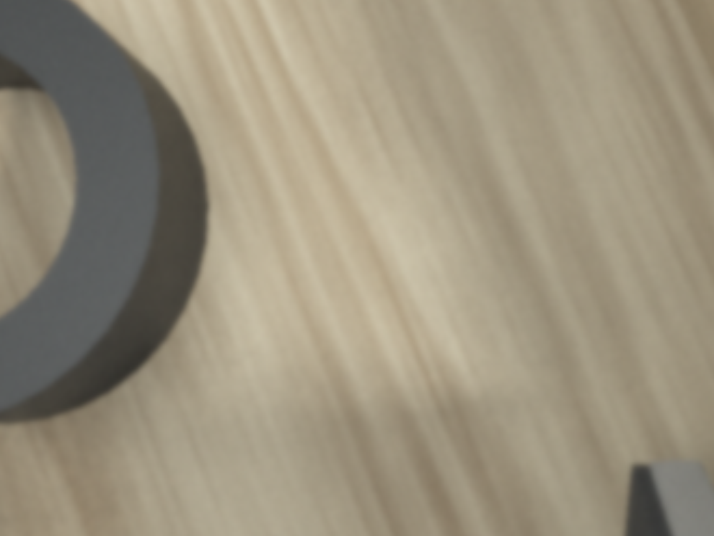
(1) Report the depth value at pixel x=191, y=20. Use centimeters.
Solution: 13.9 cm
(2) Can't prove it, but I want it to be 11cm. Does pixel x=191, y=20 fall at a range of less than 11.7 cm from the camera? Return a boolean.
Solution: False
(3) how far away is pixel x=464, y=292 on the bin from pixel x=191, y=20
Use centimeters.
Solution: 4.7 cm
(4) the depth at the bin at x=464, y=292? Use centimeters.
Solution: 13 cm
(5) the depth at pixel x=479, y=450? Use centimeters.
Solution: 12.7 cm
